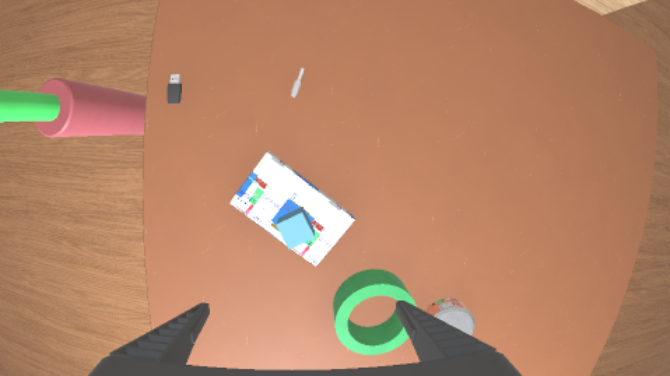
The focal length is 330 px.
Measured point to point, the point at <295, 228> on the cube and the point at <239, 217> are 9.3cm apart.
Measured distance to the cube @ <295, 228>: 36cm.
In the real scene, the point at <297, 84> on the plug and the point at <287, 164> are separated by 9.9cm, point to point.
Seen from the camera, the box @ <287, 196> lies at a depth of 38.7cm.
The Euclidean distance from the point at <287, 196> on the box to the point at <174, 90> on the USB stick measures 19.8cm.
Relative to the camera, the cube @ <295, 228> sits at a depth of 36cm.
